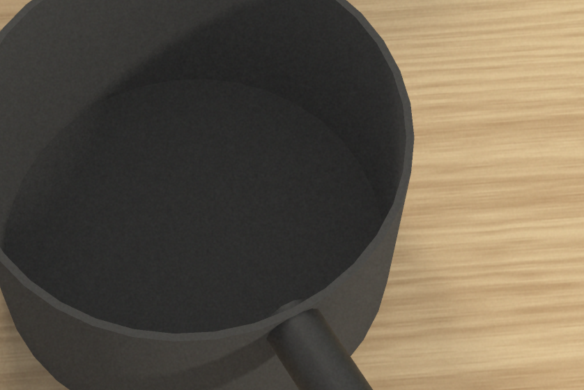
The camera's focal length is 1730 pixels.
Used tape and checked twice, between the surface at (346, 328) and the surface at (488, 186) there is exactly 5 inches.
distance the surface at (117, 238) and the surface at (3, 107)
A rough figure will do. ~3 inches
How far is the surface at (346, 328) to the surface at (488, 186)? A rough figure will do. 5 inches
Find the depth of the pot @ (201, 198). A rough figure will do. ~32 inches
